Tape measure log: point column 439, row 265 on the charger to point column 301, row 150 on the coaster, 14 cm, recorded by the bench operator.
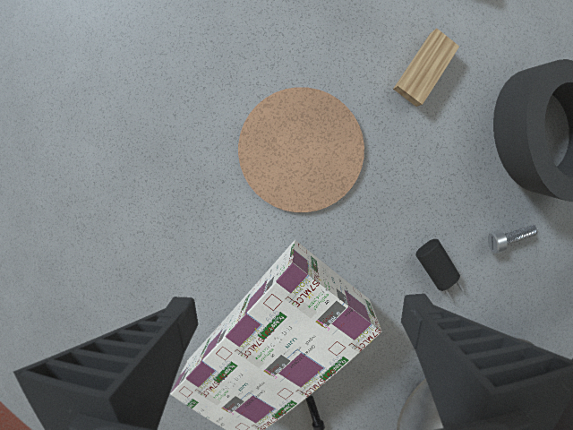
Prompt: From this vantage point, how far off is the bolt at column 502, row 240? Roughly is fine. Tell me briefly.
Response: Depth: 23 cm.

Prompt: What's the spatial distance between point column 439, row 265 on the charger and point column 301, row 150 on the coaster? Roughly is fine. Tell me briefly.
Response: It comes to 14 cm.

